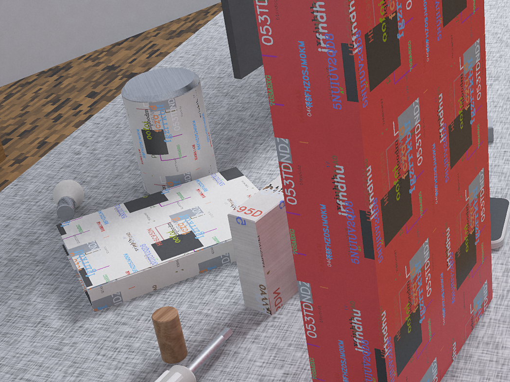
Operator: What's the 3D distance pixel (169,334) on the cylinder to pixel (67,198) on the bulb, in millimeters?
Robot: Roughly 266 millimetres in a straight line.
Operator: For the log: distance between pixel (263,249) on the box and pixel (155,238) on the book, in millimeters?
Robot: Just about 143 millimetres.
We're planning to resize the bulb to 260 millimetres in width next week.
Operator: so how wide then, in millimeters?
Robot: About 27 millimetres across.
